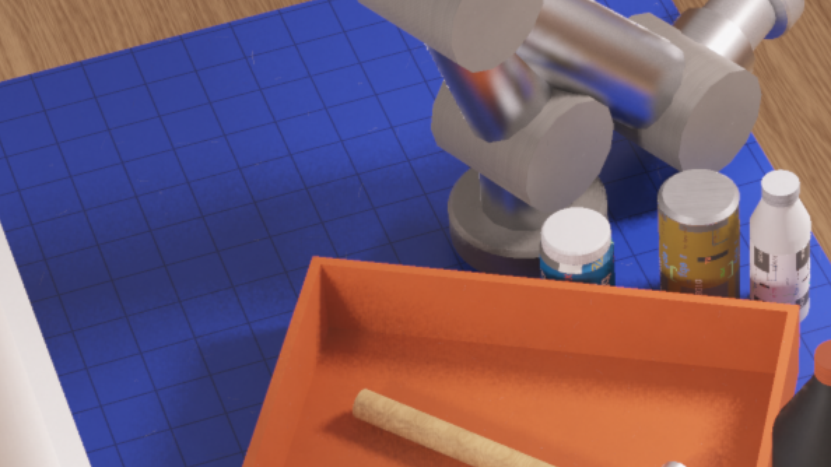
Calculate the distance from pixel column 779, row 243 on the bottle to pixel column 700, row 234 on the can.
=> 0.07 metres
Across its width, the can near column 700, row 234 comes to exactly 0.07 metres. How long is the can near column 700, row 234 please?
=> 0.11 metres
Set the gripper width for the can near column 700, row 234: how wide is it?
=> 0.07 metres
